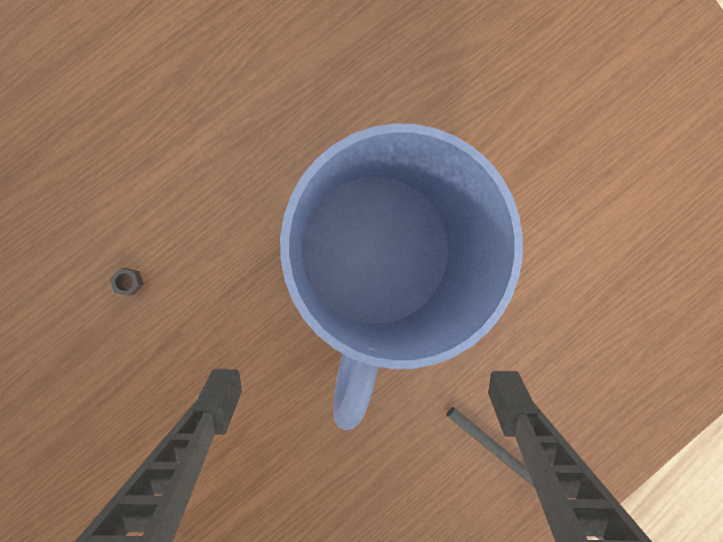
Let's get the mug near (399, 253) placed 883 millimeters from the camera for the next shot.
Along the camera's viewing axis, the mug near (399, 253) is 245 millimeters out.
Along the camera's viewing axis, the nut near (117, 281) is 234 millimeters out.
